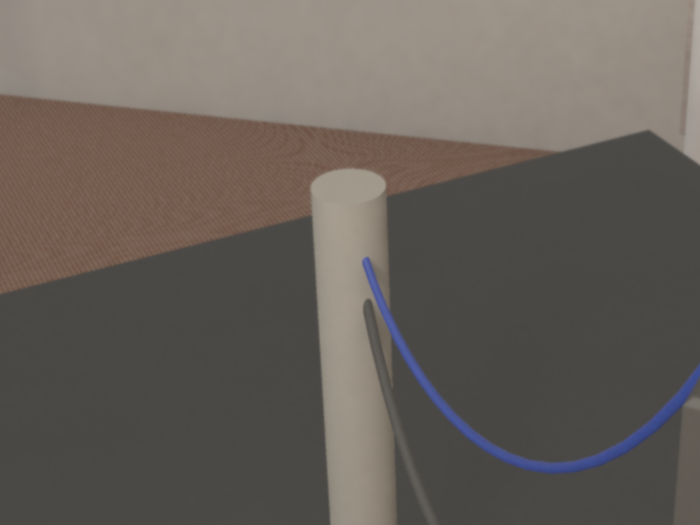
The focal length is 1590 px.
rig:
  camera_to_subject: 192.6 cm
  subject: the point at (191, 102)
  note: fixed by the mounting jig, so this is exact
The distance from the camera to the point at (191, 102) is 192.6 cm.
